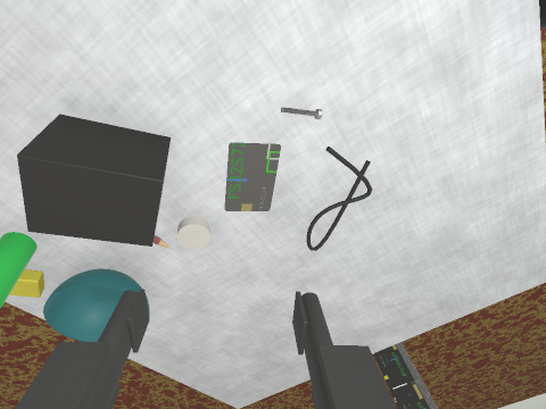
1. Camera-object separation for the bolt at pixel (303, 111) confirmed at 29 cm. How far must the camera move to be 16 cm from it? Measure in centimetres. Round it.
13 cm
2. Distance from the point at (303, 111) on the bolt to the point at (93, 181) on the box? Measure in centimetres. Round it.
19 cm
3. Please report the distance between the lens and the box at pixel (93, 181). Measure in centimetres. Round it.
21 cm
